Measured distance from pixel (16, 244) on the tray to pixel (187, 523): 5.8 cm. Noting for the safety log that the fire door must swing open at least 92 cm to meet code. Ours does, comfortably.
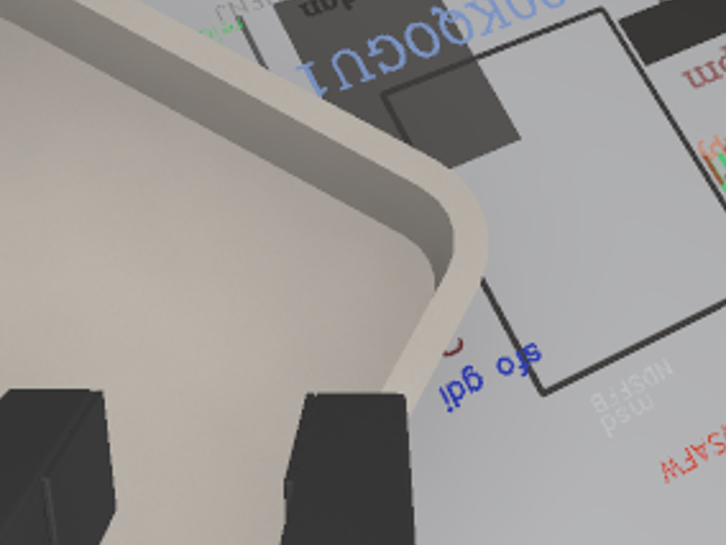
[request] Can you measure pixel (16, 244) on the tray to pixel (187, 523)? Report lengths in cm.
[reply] 5.8 cm
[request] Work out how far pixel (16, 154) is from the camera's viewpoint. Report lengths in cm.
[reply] 19.6 cm
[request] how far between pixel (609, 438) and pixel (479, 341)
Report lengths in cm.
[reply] 2.9 cm
